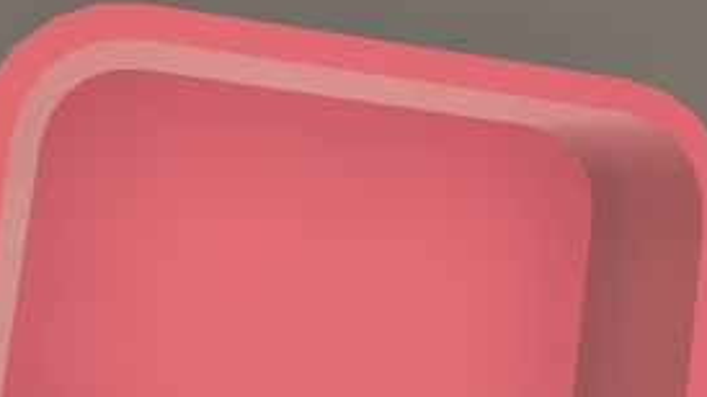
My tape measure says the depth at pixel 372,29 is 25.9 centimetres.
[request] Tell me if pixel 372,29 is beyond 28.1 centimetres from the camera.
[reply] no
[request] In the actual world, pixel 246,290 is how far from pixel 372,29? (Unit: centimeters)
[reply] 6.8 centimetres
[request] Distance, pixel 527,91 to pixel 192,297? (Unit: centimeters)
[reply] 9.2 centimetres
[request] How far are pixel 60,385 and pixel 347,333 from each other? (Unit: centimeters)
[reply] 6.4 centimetres
